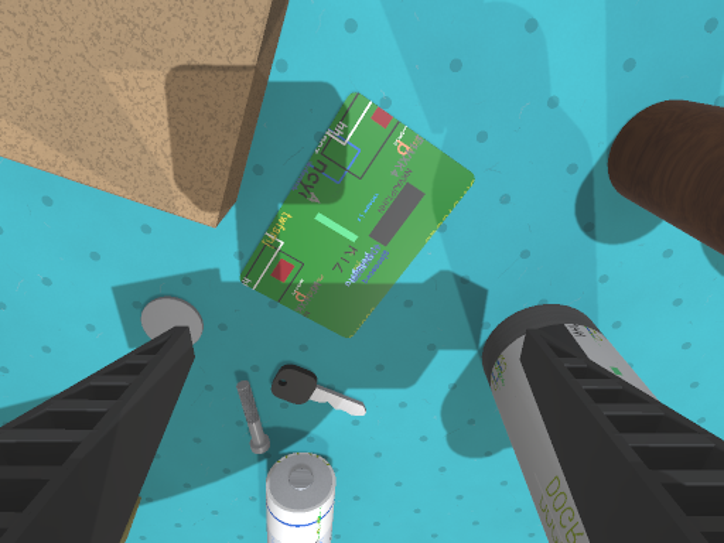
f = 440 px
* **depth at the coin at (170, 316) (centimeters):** 18.5
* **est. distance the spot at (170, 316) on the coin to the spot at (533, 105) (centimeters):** 16.1
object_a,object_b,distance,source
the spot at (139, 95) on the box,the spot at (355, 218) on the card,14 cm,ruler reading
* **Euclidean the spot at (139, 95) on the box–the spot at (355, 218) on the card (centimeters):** 14
